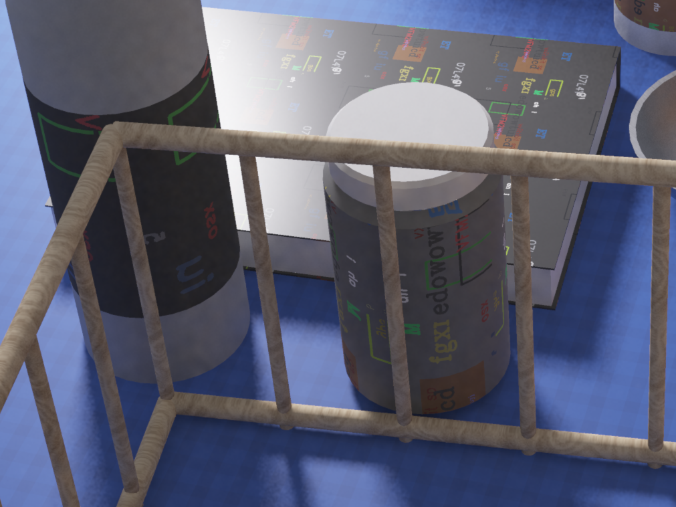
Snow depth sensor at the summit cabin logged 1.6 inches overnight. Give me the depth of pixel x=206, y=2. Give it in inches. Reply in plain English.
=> The distance between the lens and pixel x=206, y=2 is 43.9 inches.
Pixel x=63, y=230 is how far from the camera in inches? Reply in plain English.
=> Along the camera's viewing axis, pixel x=63, y=230 is 29 inches out.
